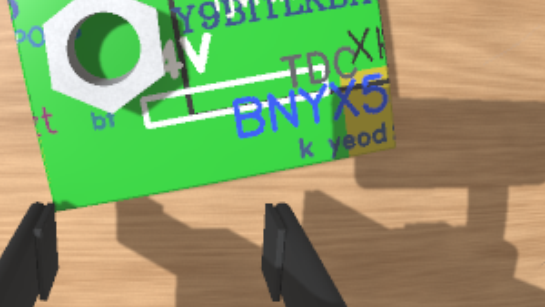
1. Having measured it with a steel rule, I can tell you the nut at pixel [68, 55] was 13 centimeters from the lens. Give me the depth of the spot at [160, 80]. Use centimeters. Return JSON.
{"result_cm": 14.8}
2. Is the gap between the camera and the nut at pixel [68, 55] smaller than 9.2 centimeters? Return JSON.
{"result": false}
